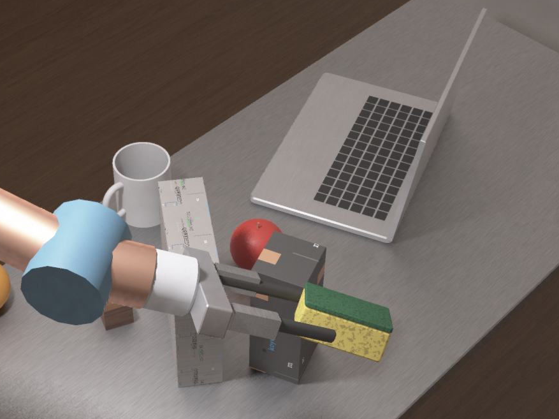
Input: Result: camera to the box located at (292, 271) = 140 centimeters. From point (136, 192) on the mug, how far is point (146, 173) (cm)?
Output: 9 centimeters
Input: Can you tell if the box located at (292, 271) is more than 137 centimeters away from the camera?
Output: Yes
